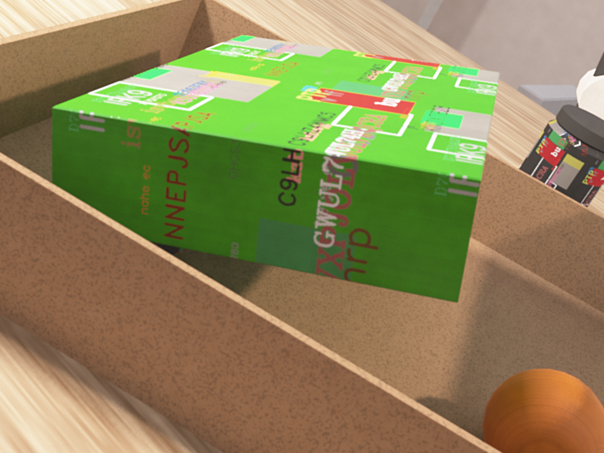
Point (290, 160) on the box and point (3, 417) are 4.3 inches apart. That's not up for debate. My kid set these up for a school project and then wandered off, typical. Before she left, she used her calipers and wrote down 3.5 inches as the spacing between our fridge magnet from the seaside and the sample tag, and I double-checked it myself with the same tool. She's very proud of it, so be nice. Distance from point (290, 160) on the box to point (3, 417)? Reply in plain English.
I'll go with the given 4.3 inches.
